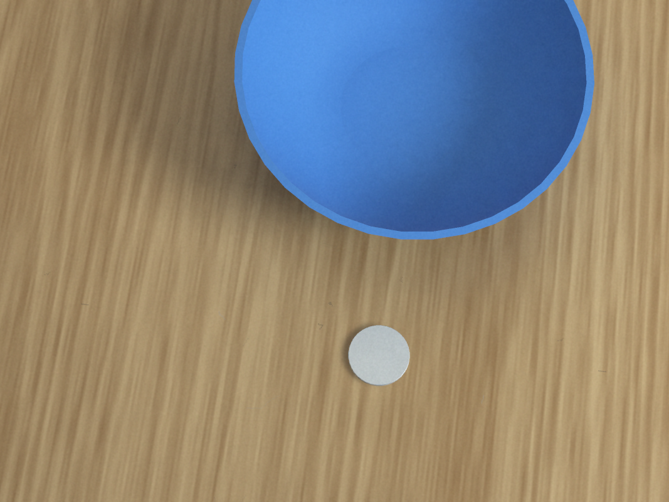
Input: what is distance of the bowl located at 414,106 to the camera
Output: 566 mm.
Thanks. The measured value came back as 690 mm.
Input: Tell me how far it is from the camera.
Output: 690 mm.
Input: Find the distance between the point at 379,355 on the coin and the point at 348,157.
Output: 100 mm.
